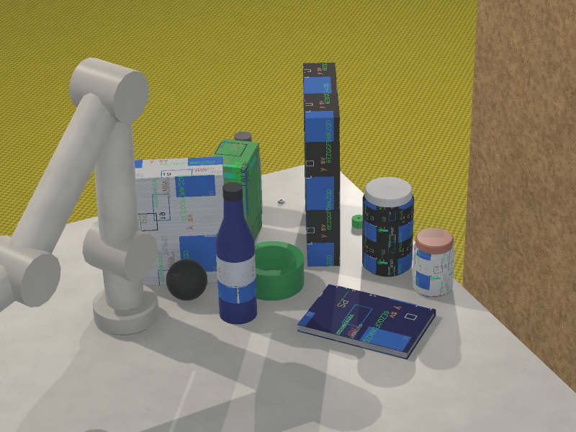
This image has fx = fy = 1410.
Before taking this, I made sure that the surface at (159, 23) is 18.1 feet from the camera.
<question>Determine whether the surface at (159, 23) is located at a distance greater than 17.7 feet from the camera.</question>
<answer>yes</answer>
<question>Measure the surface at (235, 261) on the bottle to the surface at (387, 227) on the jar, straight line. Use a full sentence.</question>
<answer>The segment joining the surface at (235, 261) on the bottle and the surface at (387, 227) on the jar has a length of 0.9 feet.</answer>
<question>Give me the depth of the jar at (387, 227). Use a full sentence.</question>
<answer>Relative to the camera, the jar at (387, 227) sits at a depth of 7.9 feet.</answer>
